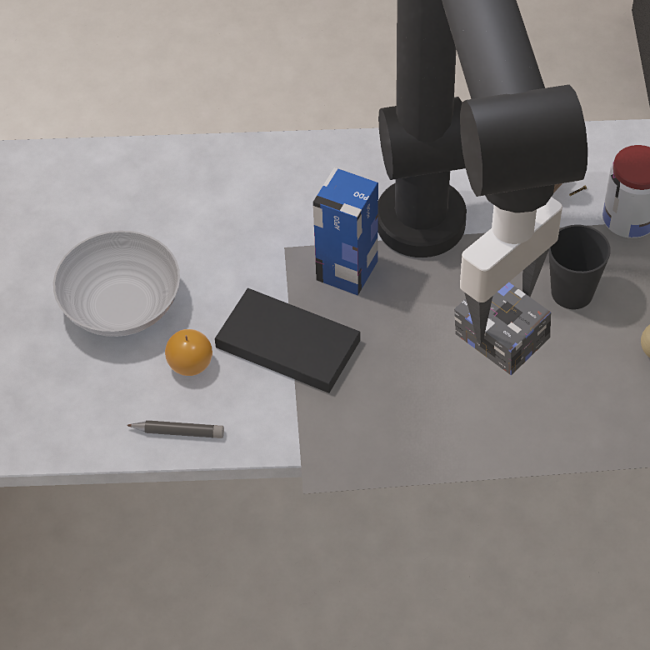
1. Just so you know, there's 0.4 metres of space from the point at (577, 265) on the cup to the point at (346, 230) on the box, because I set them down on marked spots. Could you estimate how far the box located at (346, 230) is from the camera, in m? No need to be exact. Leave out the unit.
2.6
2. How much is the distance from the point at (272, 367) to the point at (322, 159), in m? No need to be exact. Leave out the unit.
0.5
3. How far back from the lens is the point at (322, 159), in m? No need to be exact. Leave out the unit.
2.9
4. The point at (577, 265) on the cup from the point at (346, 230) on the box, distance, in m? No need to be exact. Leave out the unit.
0.4
